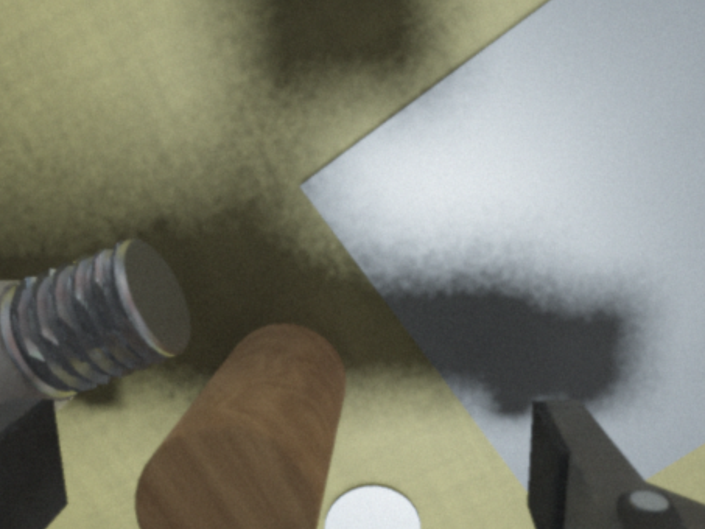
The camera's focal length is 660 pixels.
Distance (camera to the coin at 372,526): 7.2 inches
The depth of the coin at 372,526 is 7.2 inches.
